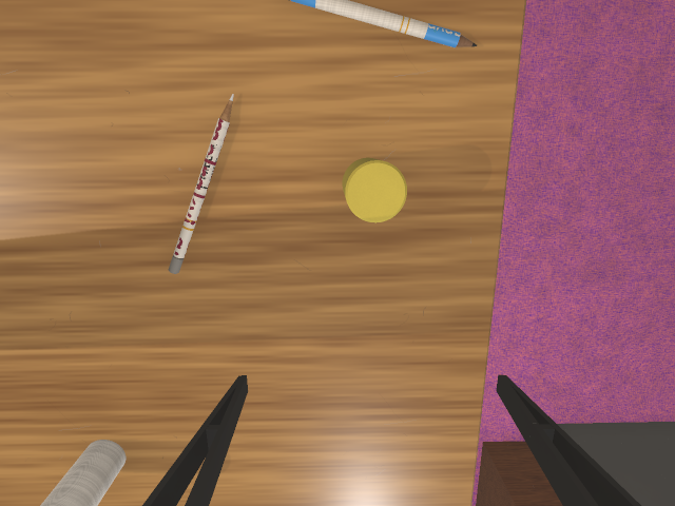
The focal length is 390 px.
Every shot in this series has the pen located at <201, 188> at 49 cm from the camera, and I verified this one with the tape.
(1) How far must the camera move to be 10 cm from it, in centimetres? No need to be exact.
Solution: It works out to 39 cm.
